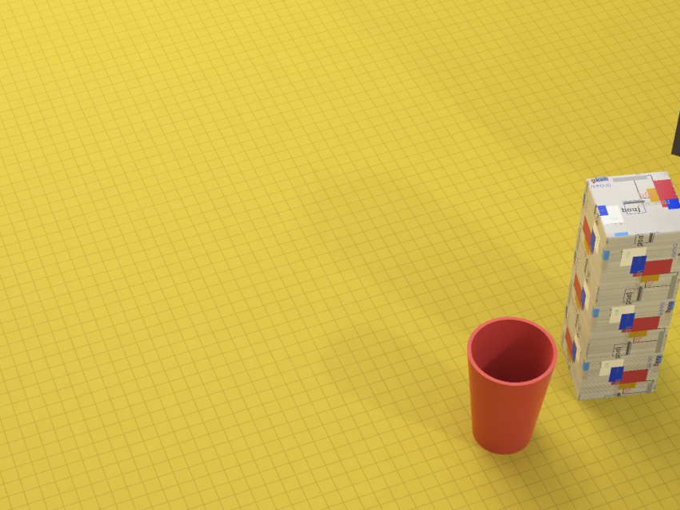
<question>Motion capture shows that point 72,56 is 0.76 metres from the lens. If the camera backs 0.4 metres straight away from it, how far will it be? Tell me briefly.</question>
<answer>It works out to 1.16 metres.</answer>
